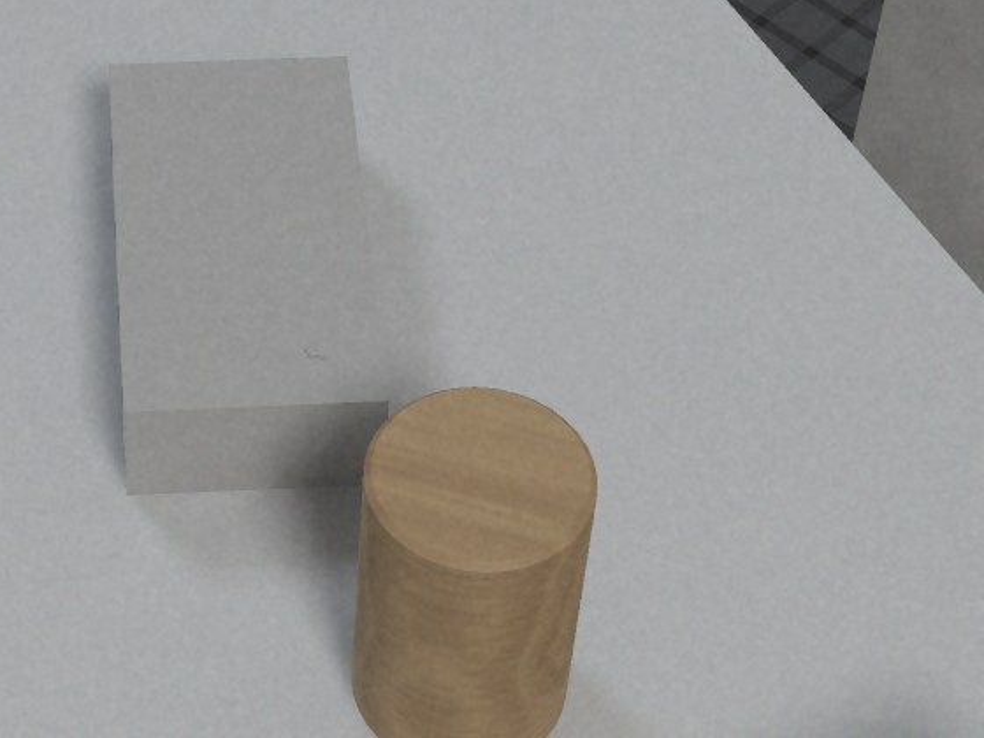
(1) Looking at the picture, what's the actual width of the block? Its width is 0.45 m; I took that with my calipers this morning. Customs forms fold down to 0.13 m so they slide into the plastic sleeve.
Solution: That 0.45 m doesn't fit this picture. I'd estimate 0.03 m.
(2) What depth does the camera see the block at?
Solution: 0.351 m
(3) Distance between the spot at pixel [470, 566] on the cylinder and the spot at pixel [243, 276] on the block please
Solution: 0.066 m
